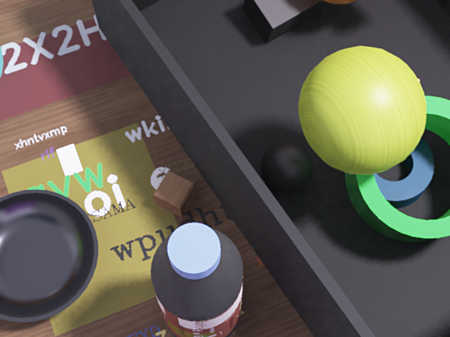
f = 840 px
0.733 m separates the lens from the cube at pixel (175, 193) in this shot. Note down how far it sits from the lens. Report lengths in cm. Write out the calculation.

Depth ~ 73.3 cm (your figure)
Answer: 73.3 cm
